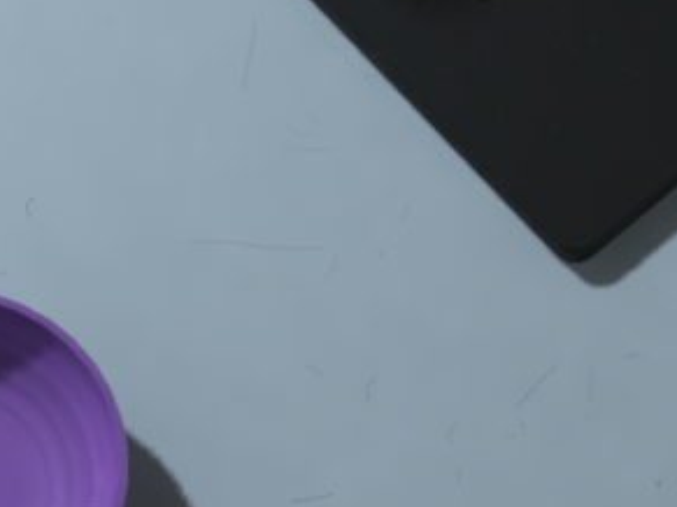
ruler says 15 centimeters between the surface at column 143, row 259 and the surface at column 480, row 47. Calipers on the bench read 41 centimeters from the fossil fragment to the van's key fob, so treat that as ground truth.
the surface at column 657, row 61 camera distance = 115 centimeters
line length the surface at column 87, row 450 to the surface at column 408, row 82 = 19 centimeters
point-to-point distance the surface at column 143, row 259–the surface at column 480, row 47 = 15 centimeters
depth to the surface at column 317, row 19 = 117 centimeters
